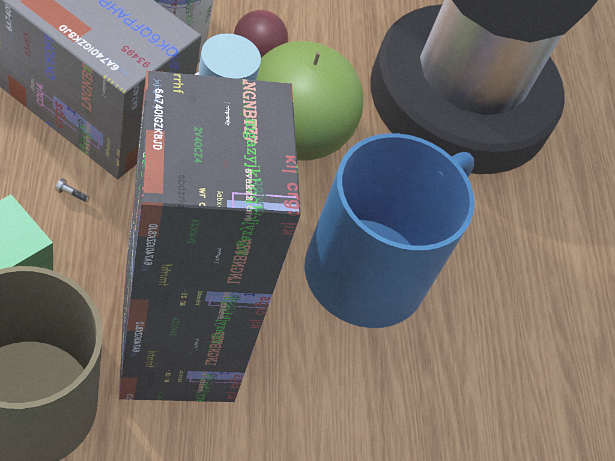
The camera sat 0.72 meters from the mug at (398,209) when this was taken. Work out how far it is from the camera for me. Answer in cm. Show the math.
Distance from the camera = 72.0 cm (your figure)
Answer: 72.0 cm
